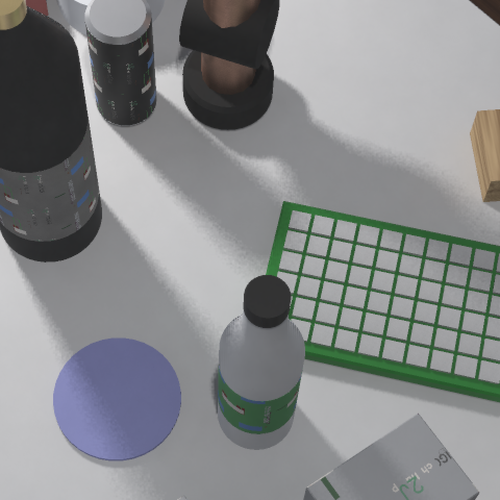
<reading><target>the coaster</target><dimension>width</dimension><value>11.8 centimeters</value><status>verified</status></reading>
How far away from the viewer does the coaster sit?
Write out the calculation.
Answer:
Real size ≈ 11.8 cm (from the question)
Edges: (53, 399), (180, 399)
Size in pixels = 180 - 53 = 127 px
Focal length ≈ 1380 px
Distance = focal length × real size / size in pixels = 1380 × 11.8 / 127 = 128.2 cm
